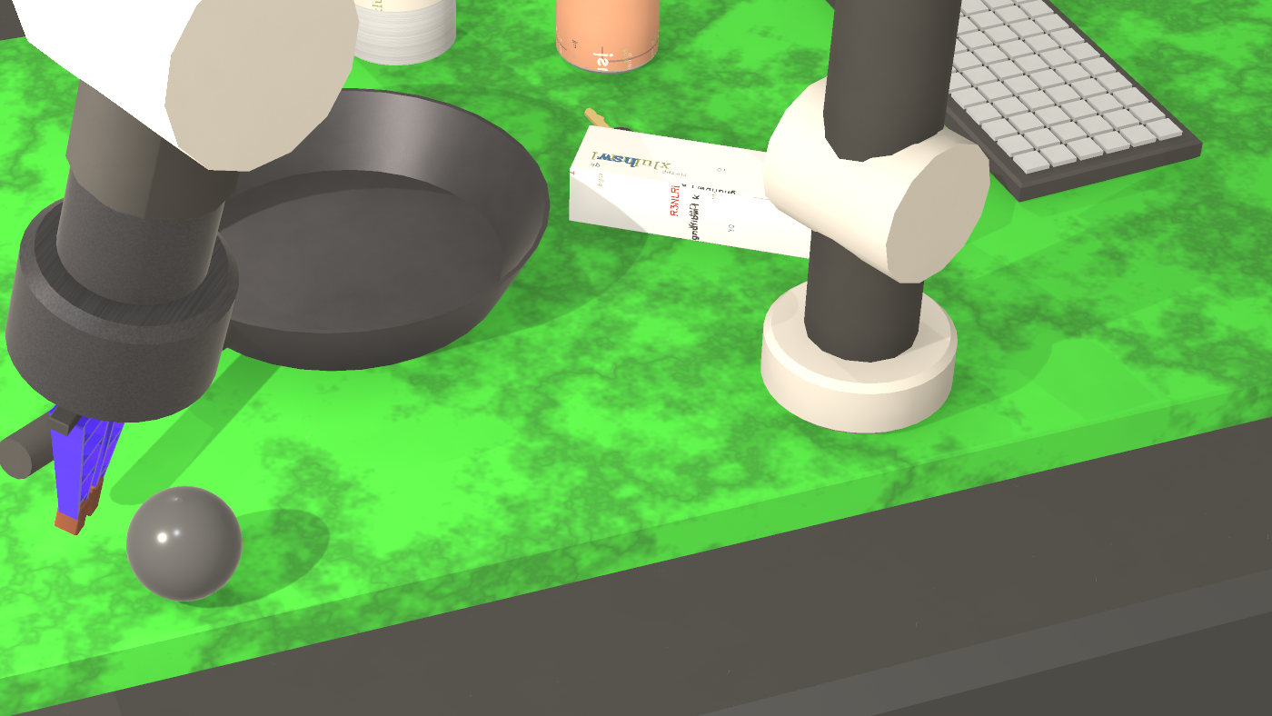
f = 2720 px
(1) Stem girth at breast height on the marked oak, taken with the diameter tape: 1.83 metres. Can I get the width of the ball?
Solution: Roughly 0.06 metres
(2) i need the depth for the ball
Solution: Roughly 1.31 metres
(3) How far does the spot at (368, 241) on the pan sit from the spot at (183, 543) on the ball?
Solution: Roughly 0.32 metres
